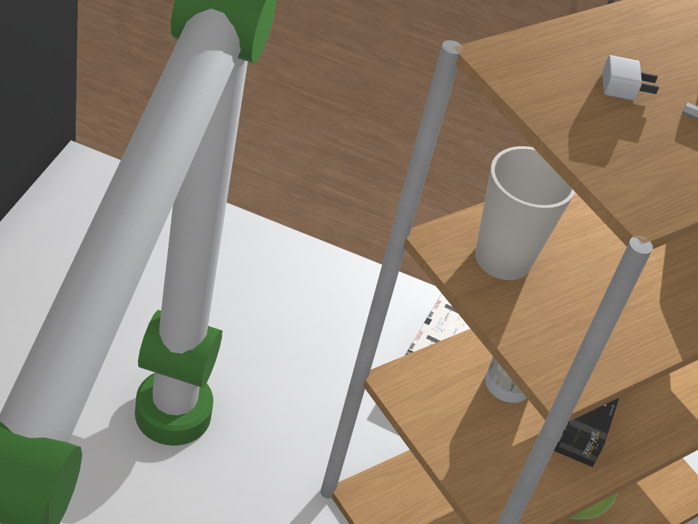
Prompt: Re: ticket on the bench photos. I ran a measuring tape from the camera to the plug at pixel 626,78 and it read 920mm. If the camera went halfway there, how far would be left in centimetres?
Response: 46 centimetres

